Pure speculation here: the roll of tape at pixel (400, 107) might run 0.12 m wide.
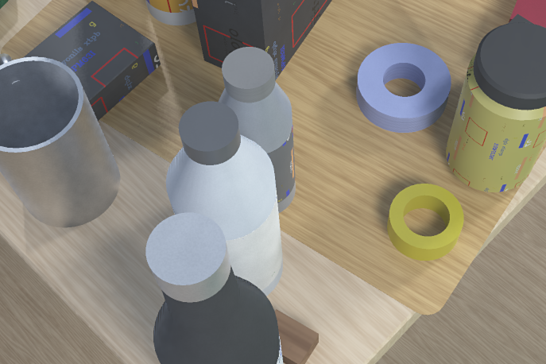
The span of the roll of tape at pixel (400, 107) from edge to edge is 0.069 m.
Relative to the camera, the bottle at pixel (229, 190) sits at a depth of 0.404 m.
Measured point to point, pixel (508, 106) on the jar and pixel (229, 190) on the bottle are 0.182 m apart.
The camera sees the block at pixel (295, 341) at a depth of 0.494 m.
